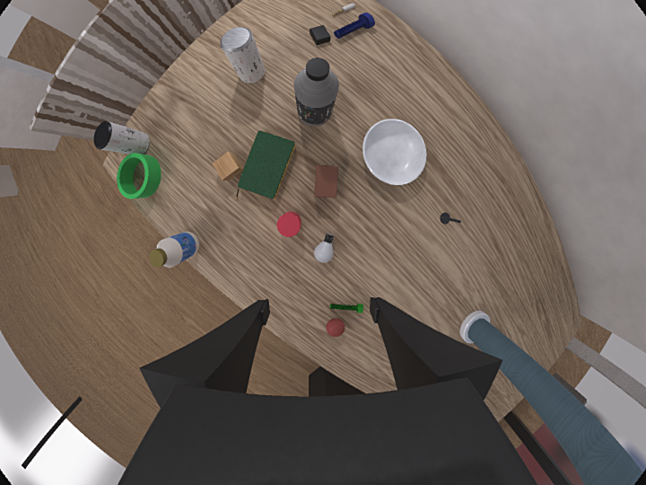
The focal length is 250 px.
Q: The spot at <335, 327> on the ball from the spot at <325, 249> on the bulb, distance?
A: My estimate is 6.4 in.
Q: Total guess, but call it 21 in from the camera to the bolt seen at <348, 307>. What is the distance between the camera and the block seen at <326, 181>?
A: Around 16.2 in.
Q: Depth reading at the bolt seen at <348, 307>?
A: Looks like 19.3 in.
